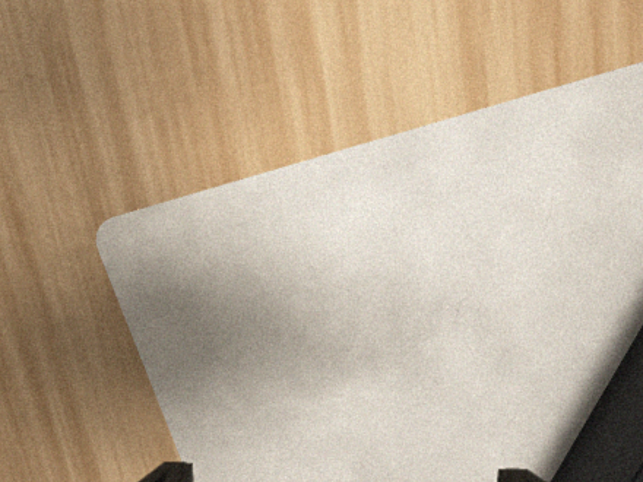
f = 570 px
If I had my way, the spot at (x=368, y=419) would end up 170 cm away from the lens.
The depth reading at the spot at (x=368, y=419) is 23.5 cm.
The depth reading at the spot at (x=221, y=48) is 19.3 cm.
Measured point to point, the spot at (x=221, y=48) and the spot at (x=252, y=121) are 2.7 cm apart.
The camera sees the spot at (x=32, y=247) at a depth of 21.5 cm.
